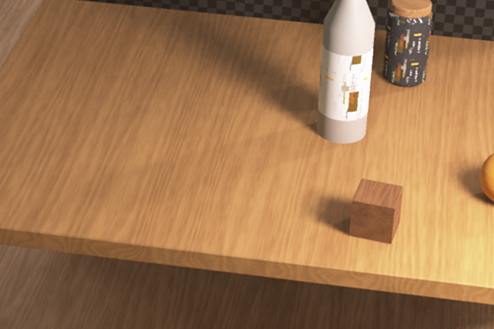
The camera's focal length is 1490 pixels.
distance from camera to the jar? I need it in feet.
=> 7.8 ft
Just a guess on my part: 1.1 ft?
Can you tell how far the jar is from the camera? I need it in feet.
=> 7.8 ft
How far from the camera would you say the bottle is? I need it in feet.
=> 7.2 ft
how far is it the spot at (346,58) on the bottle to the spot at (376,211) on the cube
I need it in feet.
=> 0.9 ft
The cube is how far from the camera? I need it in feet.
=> 6.6 ft
